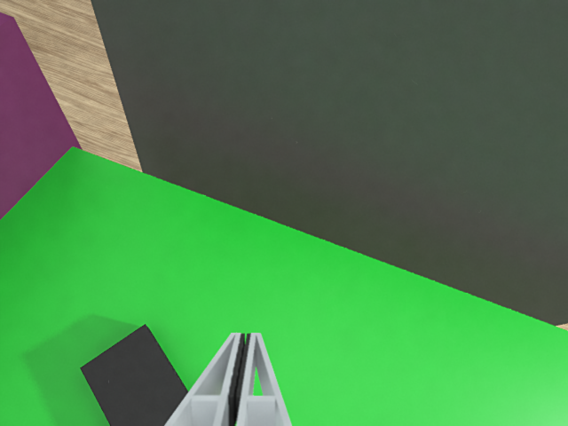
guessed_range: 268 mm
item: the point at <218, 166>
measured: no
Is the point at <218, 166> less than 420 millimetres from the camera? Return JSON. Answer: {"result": false}
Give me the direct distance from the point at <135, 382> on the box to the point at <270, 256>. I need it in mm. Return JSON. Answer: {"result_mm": 190}
